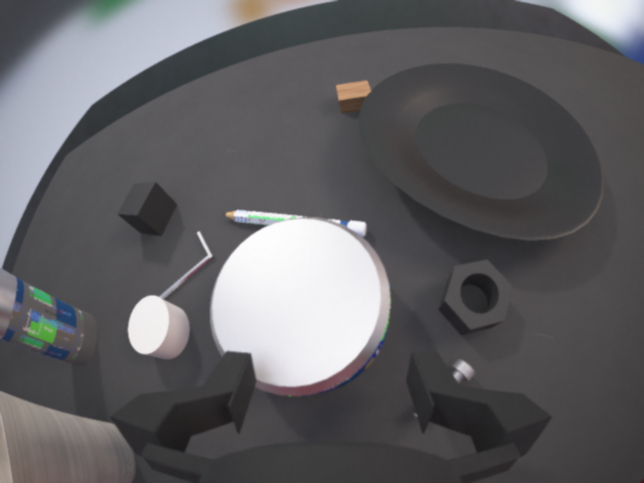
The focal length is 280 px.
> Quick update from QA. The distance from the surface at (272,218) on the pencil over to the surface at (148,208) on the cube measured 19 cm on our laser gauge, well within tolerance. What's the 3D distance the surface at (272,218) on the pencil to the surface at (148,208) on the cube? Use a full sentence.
The surface at (272,218) on the pencil and the surface at (148,208) on the cube are 19 cm apart.
